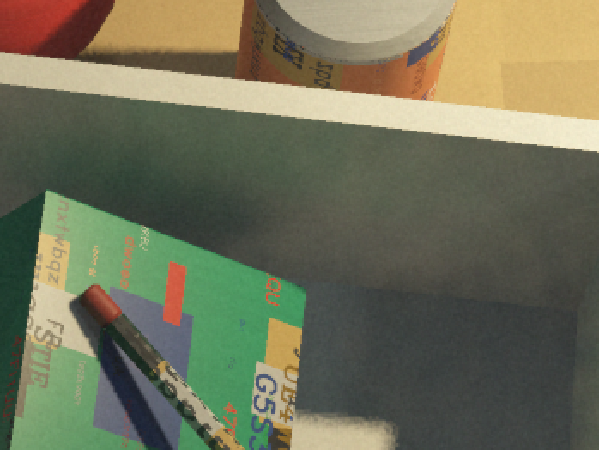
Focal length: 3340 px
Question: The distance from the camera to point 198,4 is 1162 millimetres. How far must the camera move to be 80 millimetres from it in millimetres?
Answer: 1082 millimetres

